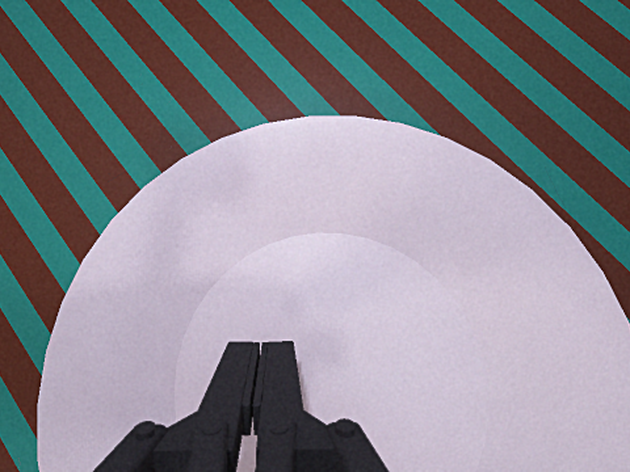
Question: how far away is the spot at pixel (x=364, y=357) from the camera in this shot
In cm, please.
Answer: 15.3

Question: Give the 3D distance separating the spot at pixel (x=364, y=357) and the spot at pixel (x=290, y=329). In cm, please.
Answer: 3.1

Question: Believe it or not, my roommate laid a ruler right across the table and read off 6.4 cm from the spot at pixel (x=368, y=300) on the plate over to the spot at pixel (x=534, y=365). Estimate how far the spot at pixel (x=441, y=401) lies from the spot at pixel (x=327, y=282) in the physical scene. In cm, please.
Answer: 6.3

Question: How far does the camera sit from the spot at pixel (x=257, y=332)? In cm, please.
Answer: 15.5

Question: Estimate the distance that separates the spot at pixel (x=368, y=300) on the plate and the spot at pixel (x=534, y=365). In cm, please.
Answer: 6.4

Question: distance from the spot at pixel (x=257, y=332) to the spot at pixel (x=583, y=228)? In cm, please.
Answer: 14.2

